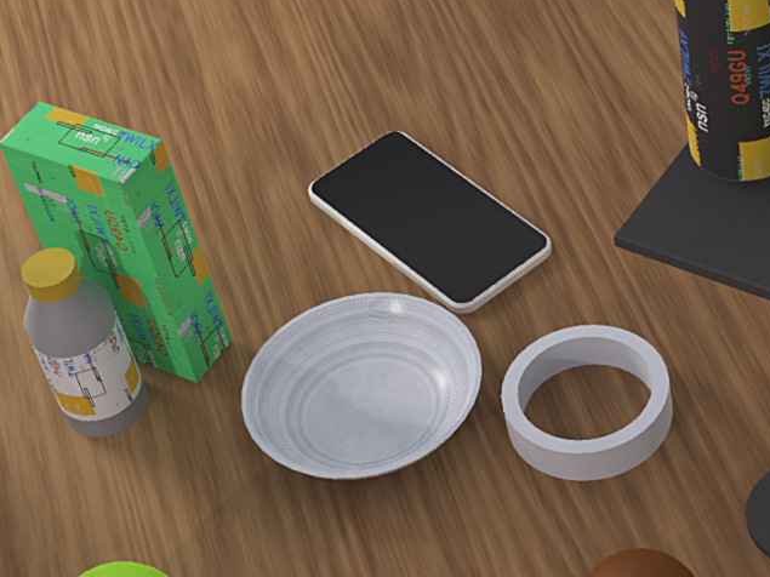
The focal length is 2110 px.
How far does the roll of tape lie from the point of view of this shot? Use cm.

115

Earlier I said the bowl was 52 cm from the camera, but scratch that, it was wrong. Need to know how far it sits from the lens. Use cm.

123

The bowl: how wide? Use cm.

14

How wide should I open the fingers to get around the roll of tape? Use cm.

9

